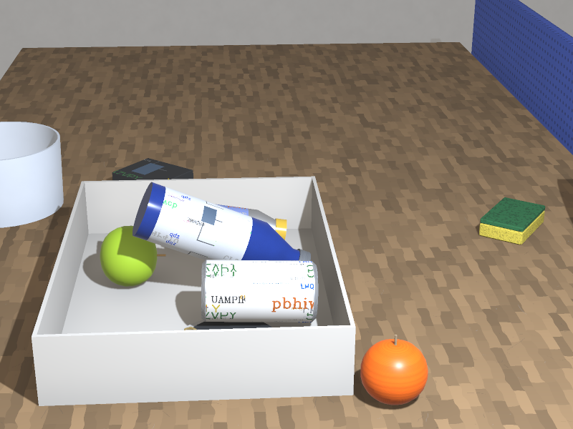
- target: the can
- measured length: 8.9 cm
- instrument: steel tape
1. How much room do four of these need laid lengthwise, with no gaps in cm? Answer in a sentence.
Going by the figure you gave, it's 35.6 cm.
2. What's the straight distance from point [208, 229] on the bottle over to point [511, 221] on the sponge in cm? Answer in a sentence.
It comes to 32.2 cm.
